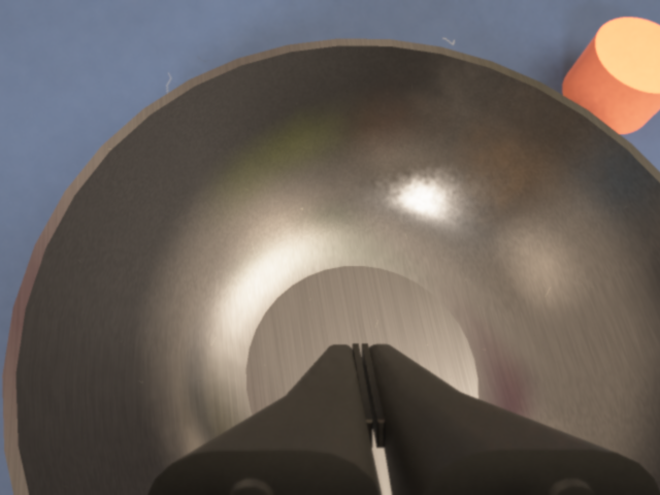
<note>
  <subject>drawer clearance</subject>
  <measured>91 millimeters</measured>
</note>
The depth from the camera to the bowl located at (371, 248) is 216 millimeters.
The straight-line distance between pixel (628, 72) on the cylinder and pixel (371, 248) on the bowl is 129 millimeters.
